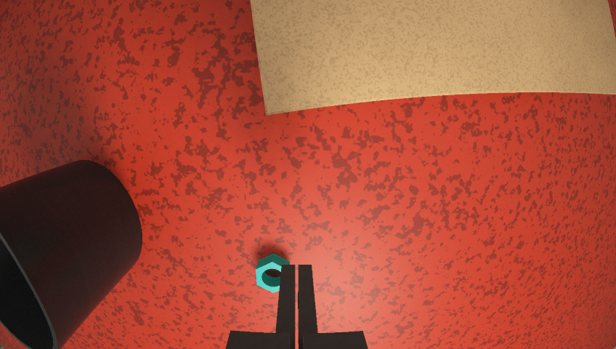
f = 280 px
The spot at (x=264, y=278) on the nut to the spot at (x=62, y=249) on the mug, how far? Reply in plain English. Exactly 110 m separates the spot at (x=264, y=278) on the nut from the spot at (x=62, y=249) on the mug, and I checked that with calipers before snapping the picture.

110 m can't be right. It looks like about 112 mm.

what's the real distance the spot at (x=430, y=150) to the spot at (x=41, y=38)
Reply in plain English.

I'd say 280 mm.

